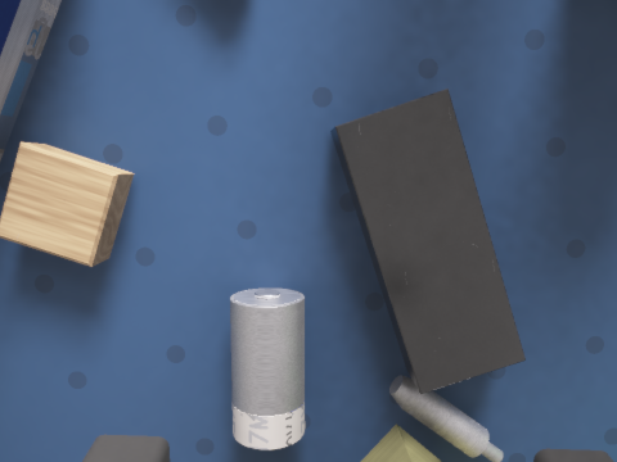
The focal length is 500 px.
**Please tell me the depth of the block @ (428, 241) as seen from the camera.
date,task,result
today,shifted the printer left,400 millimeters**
164 millimeters

